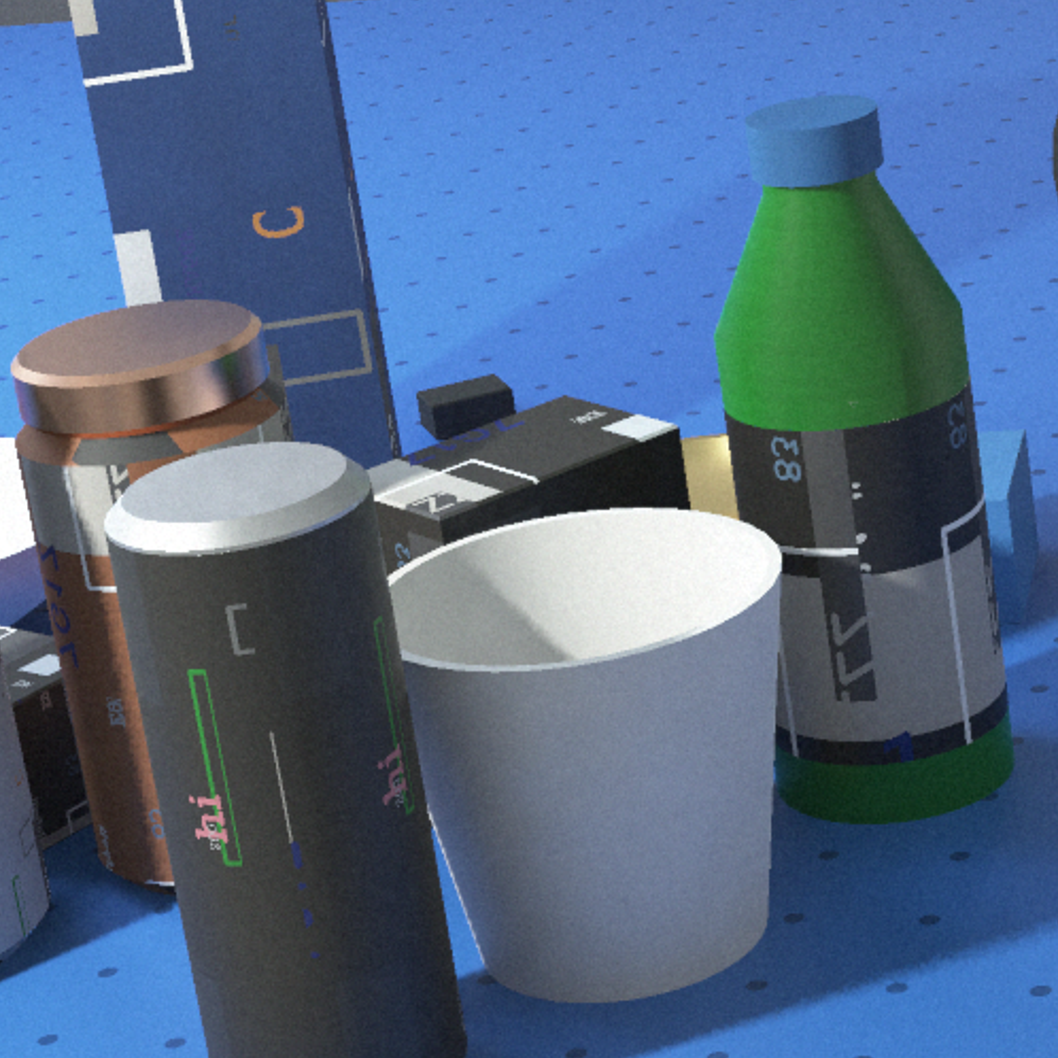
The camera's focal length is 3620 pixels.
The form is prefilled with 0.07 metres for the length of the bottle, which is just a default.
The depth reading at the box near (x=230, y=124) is 1.005 metres.
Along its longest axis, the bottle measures 0.168 metres.
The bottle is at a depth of 0.81 metres.
